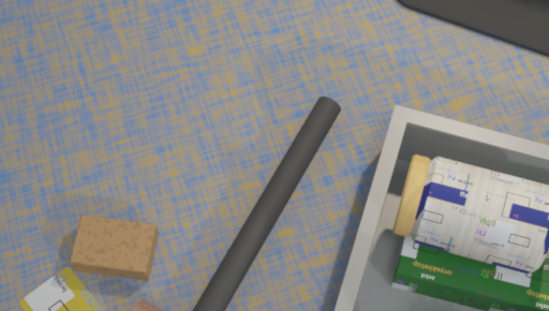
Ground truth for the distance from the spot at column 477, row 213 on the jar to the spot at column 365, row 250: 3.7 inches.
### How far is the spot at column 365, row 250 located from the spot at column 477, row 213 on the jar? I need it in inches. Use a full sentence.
Measured point to point, the spot at column 477, row 213 on the jar and the spot at column 365, row 250 are 3.7 inches apart.

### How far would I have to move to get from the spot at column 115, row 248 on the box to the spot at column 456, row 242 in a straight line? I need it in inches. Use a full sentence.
From the spot at column 115, row 248 on the box to the spot at column 456, row 242 it is 11.5 inches.

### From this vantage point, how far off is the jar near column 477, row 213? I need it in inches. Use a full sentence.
The camera is separated from the jar near column 477, row 213 by 27.7 inches.

